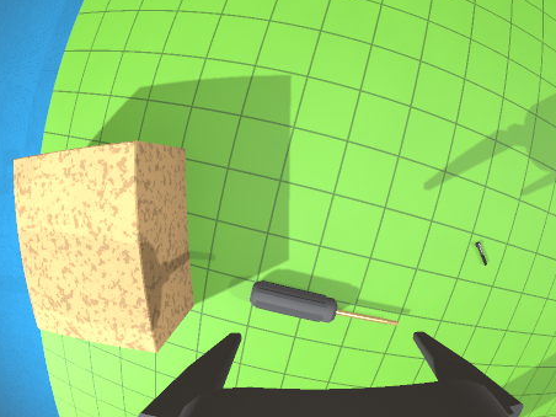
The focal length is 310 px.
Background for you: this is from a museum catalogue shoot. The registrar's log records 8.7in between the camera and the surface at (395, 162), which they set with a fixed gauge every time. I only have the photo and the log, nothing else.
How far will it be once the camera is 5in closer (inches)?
3.7
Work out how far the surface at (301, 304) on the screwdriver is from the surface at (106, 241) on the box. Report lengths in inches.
5.5
